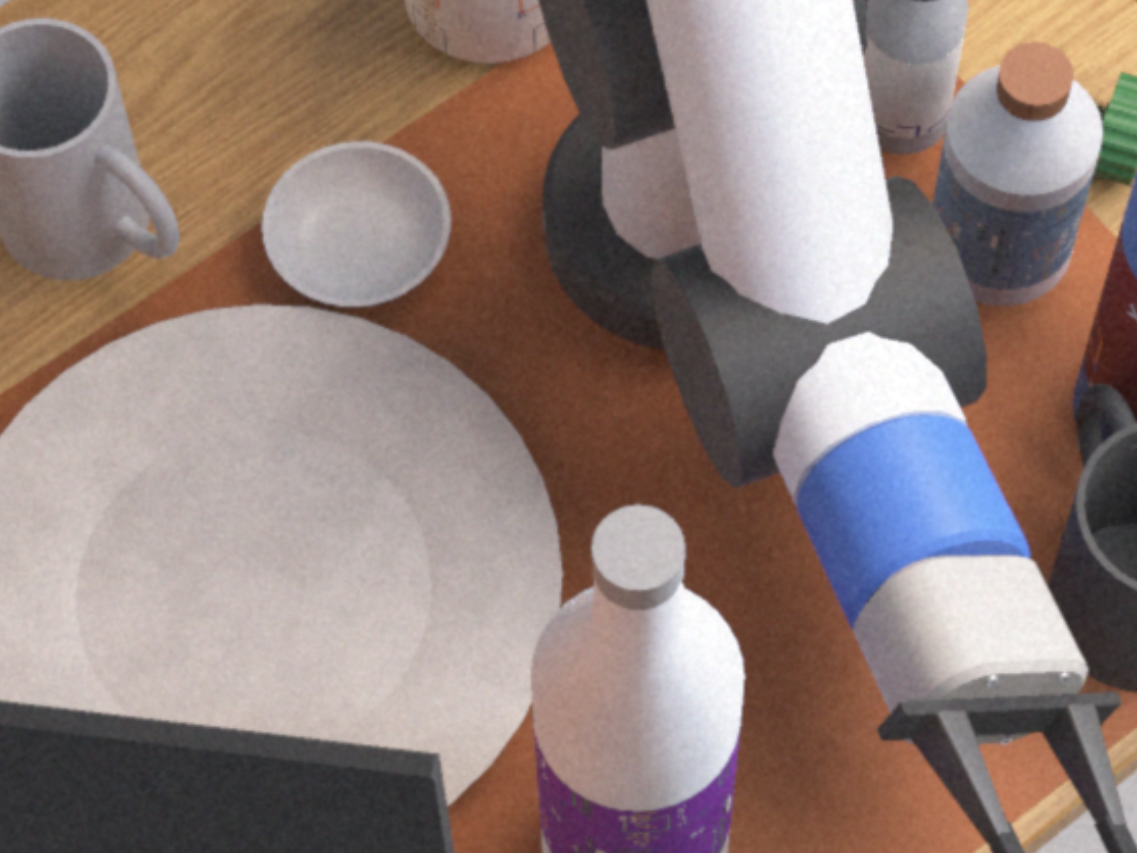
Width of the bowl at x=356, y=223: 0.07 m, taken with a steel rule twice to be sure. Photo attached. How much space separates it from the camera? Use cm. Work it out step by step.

Actual size ≈ 7.0 cm (given)
Edges: (264, 223), (450, 223)
Size in the image = 450 - 264 = 186 px
Focal length ≈ 3170 px
Distance = focal length * actual size / size in the image = 3170 * 7.0 / 186 = 119.3 cm
